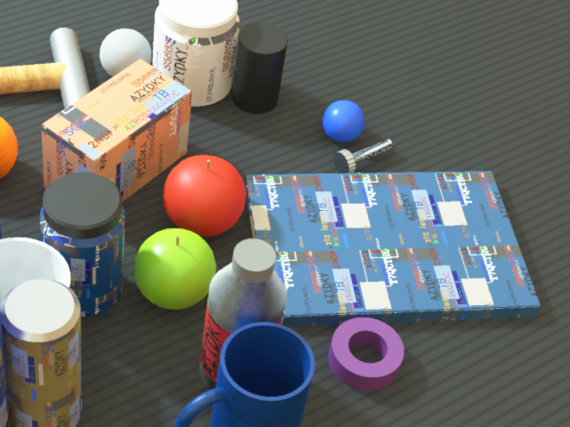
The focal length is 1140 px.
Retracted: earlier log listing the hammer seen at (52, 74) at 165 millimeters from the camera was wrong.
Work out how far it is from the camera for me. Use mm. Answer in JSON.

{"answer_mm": 1073}

